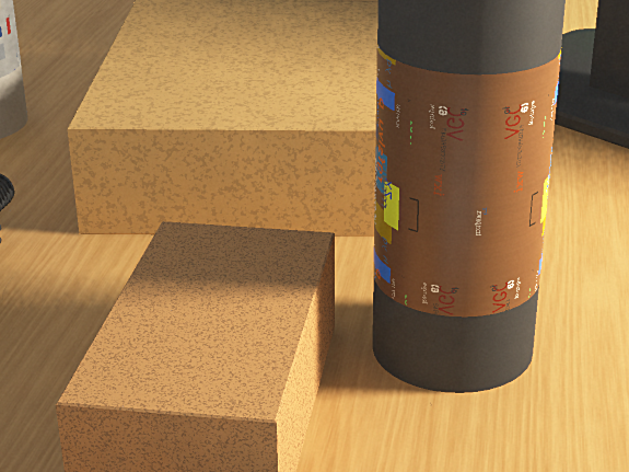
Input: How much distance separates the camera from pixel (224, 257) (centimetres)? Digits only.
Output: 54.9
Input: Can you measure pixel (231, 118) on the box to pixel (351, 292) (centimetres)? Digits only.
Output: 11.8
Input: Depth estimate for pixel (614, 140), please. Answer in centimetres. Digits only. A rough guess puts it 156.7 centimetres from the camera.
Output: 78.6
